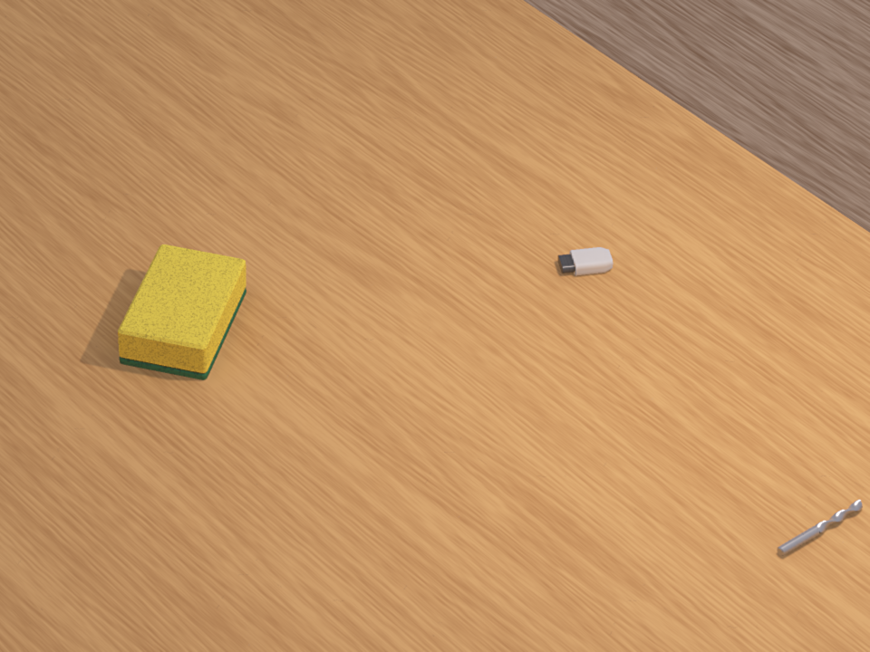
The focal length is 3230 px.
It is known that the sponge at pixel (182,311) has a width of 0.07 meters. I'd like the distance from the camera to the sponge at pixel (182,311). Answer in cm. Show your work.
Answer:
True size = 7.0 cm (your figure)
Opposite edges: (137, 291), (227, 332)
Size in the image = √((227 − 137)² + (332 − 291)²) = 99 px
Depth = focal length × true size / size in the image = 3230 × 7.0 / 99 = 228.4 cm
